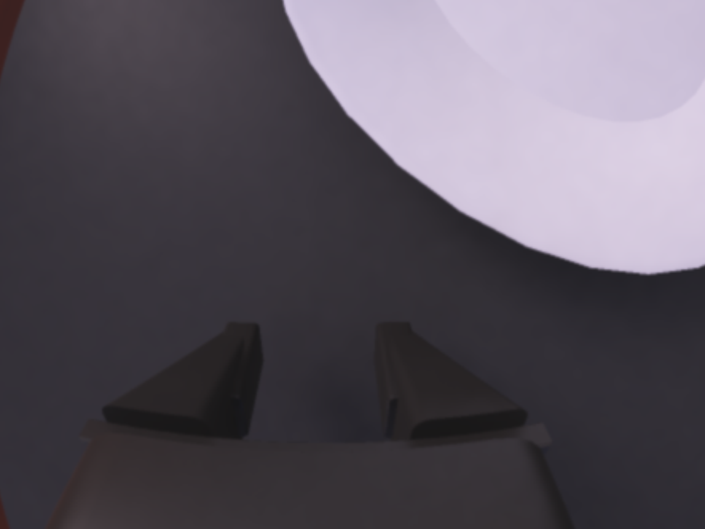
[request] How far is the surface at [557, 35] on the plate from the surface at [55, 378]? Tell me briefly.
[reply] roughly 24 cm
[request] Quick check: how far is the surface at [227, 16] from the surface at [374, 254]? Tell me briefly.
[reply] I get 10 cm.
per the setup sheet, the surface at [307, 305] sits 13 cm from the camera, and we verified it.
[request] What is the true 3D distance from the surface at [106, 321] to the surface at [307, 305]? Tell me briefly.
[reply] It comes to 9 cm.
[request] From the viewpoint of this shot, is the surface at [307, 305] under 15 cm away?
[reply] yep
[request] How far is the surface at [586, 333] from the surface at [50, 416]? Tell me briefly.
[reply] I get 23 cm.
